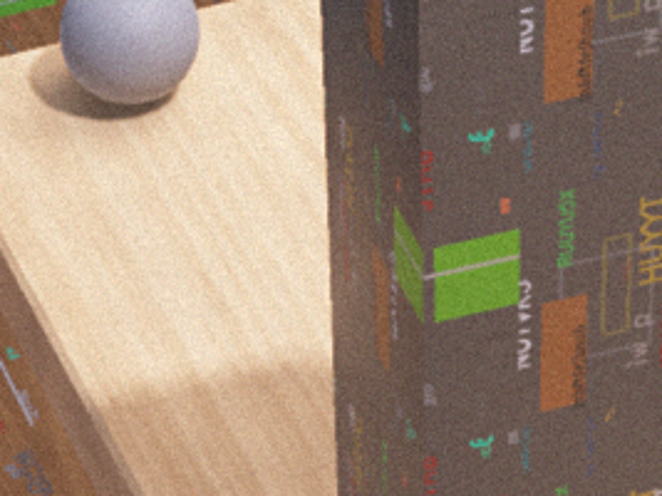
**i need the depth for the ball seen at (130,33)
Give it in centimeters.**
95.2 cm

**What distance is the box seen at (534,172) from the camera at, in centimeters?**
70.5 cm

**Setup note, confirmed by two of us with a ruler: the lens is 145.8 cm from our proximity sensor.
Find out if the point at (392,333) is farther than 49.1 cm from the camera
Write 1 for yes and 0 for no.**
1

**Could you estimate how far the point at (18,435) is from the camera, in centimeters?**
201.5 cm

